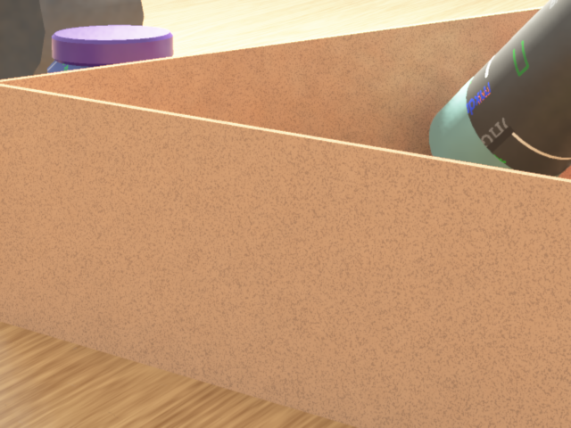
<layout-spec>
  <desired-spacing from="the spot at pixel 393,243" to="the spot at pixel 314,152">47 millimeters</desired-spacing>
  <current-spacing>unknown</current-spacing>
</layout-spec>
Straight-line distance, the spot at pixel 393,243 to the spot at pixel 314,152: 55 millimeters.
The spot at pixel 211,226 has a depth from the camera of 928 millimeters.
